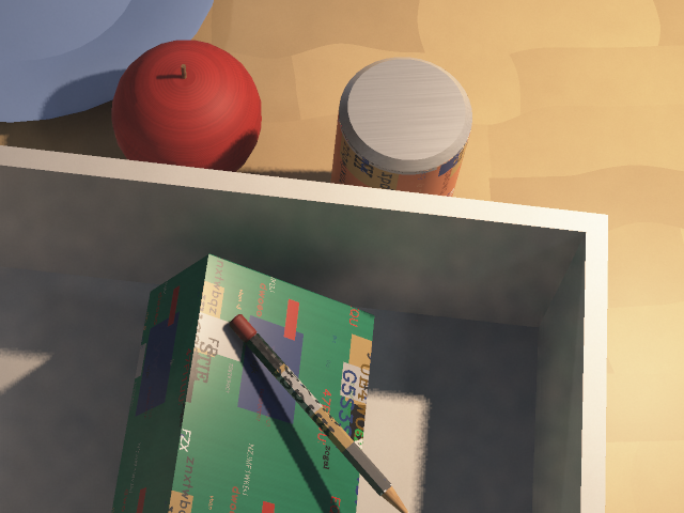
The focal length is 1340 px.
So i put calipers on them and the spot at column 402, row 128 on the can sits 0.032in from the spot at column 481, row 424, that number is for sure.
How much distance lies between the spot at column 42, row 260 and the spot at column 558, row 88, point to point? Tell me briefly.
~12.7in
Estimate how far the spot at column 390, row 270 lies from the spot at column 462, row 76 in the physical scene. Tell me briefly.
roughly 6.8in
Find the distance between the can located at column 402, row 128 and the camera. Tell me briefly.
25.7in.
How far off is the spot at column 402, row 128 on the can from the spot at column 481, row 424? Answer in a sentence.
It looks closer to 6.7in, so I'd double-check that 0.032in.
